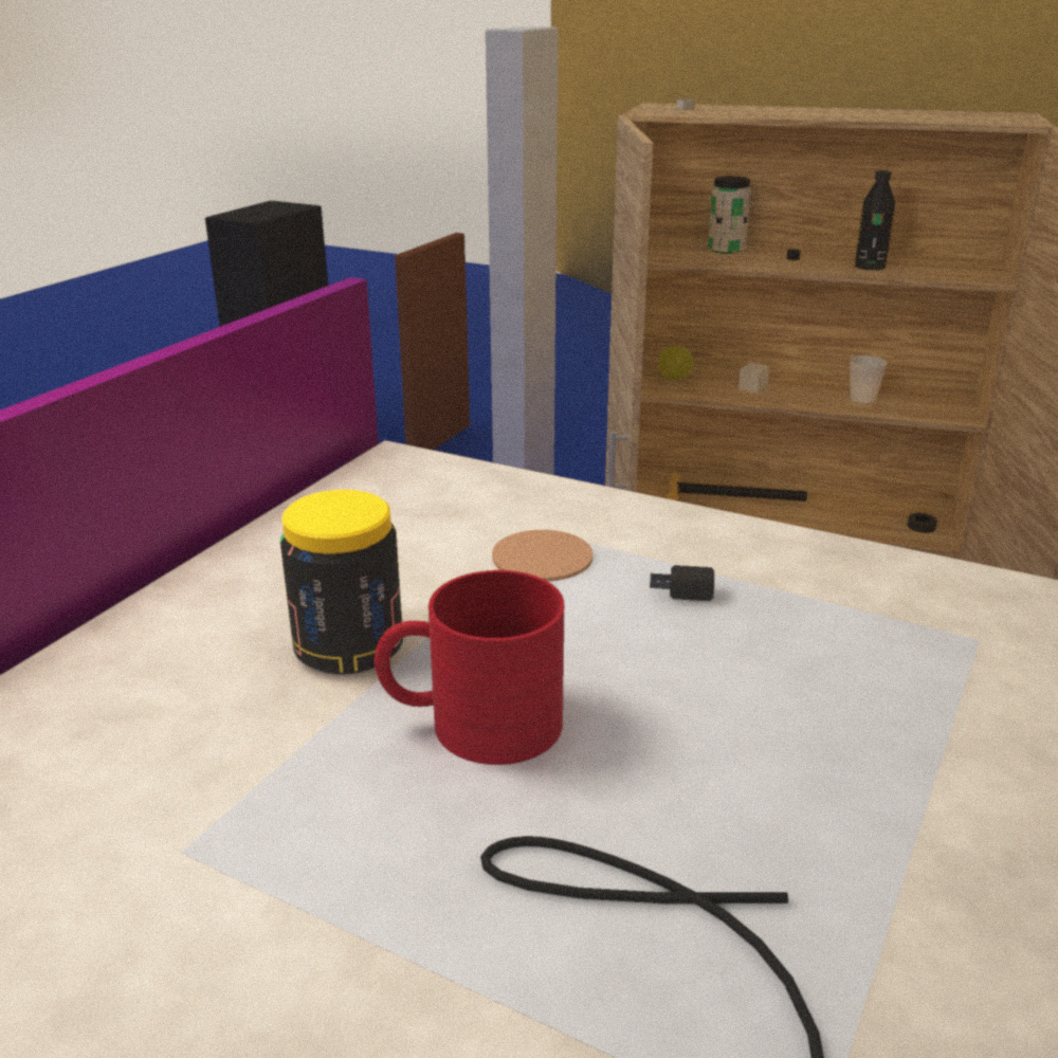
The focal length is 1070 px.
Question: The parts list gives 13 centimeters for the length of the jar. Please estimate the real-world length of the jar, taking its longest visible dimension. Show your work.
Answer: Actual span ≈ 13.0 cm, as given
So the length is 13.0 cm.
